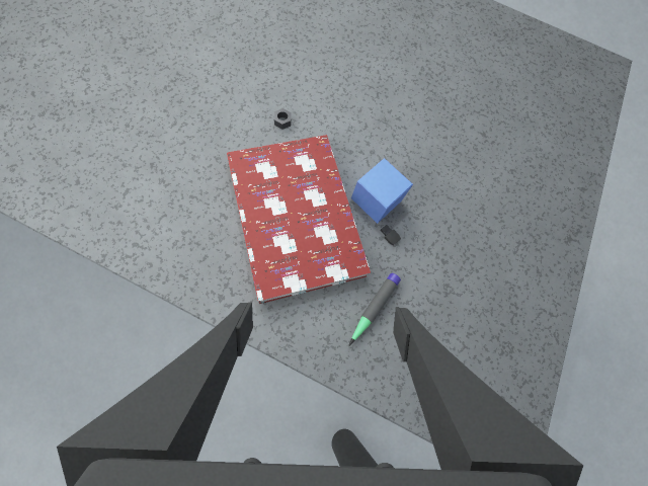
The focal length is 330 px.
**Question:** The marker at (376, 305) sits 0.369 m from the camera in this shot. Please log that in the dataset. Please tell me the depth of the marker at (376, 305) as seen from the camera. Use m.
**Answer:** 0.369 m

